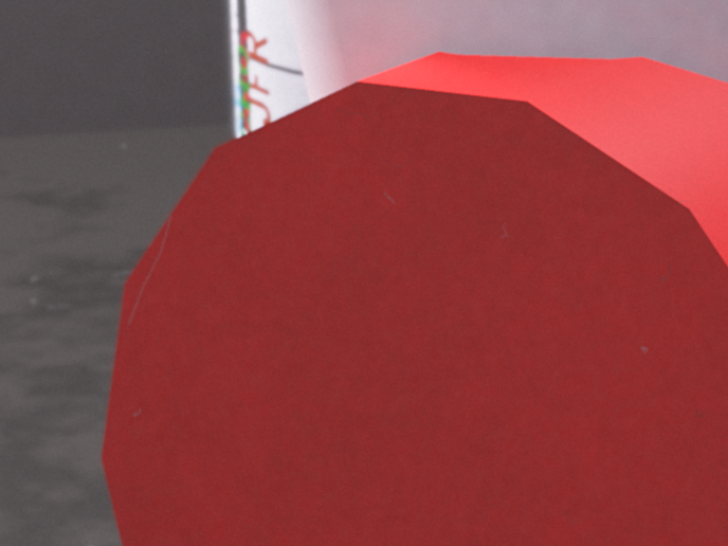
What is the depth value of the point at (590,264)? Roughly 0.48m
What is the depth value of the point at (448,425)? Roughly 0.49m
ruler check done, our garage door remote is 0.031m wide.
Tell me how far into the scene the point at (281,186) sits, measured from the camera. Roughly 0.5m
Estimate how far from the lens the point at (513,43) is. Roughly 0.5m
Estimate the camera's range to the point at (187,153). Roughly 1.12m
